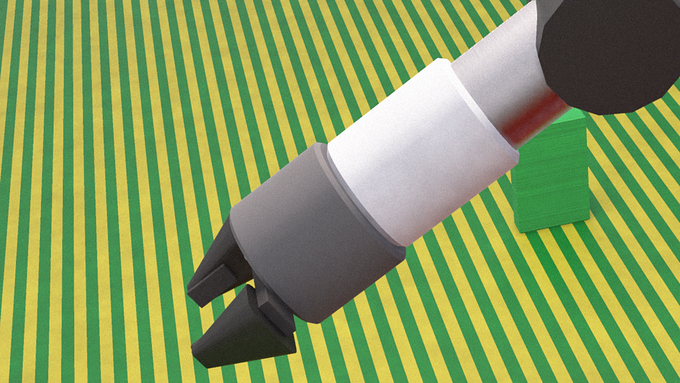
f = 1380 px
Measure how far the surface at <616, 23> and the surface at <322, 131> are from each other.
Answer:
214 cm
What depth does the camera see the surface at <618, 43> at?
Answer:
60.9 cm
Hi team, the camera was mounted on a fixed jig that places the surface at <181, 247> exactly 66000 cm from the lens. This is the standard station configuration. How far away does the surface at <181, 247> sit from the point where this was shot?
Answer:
I think there's been a mix-up: it looks like 244.5 cm, not 66000 cm.
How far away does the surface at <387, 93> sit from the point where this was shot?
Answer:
283.6 cm
